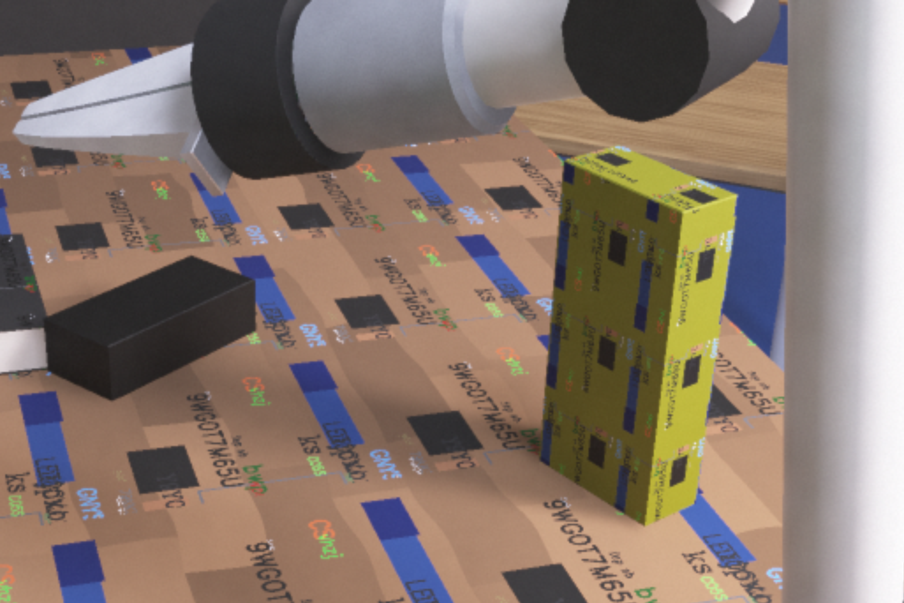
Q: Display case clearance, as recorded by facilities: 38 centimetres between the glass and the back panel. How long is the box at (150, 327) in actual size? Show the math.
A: Depth: about 103.2 cm
Edges: (50, 371), (254, 283)
Span in the image = sqrt((254 - 50)^2 + (371 - 283)^2) = 222 px
Focal length: about 1670 px
Actual span = depth * span in the image / focal length = 103.2 * 222 / 1670 = 13.7 cm
